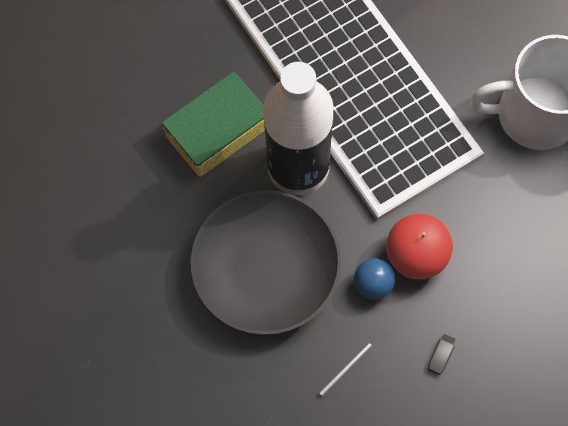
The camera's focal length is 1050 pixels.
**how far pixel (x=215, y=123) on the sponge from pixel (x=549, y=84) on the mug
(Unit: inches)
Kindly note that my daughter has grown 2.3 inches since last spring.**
13.9 inches

